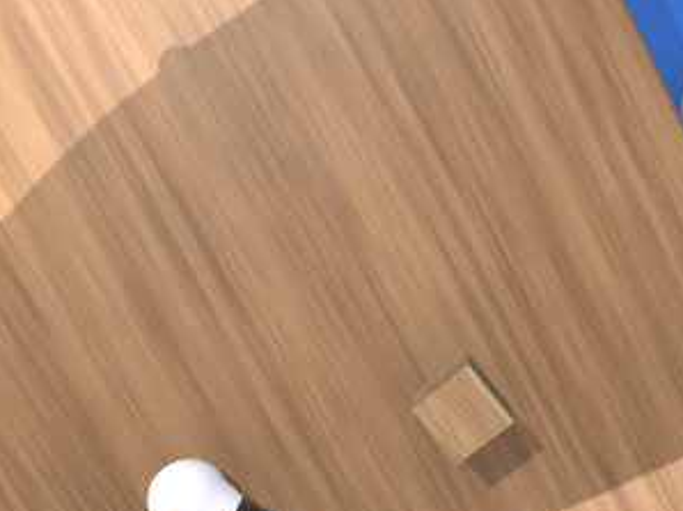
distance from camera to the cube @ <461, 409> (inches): 12.5
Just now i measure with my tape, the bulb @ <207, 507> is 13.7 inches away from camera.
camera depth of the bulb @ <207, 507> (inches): 13.7
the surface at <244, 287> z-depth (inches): 14.6
